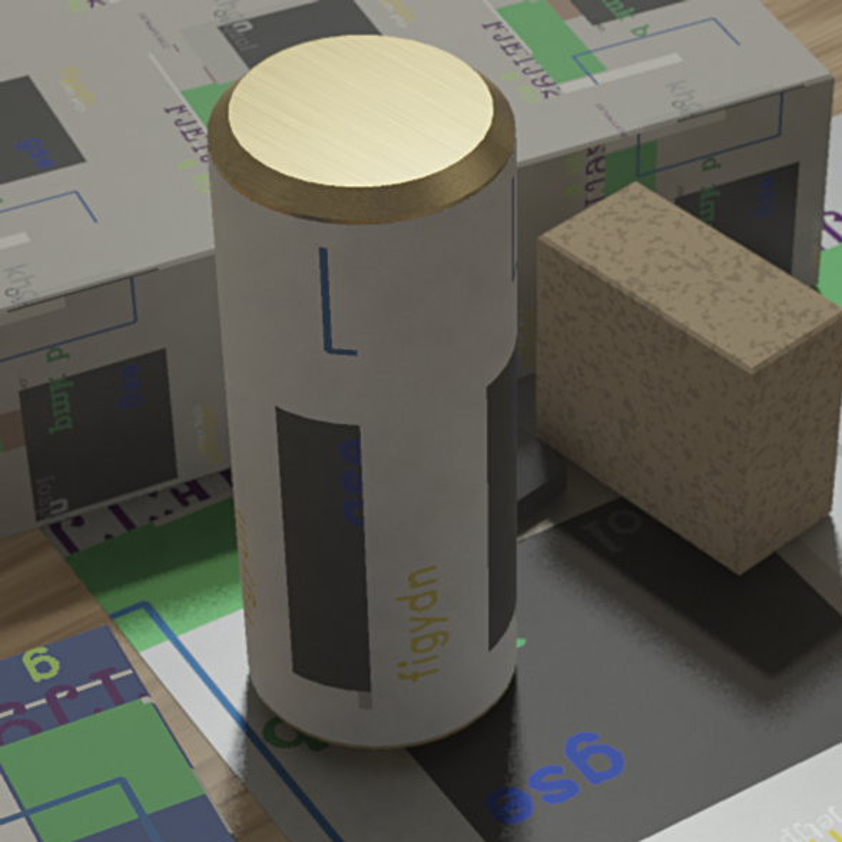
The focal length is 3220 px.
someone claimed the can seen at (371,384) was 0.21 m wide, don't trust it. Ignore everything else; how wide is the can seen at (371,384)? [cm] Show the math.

Distance from the camera ≈ 57.8 cm
Opposite edges: (226, 392), (516, 392)
Apparent size = 516 - 226 = 290 px
Physical size = distance from the camera × apparent size / focal length = 57.8 × 290 / 3220 = 5.2 cm
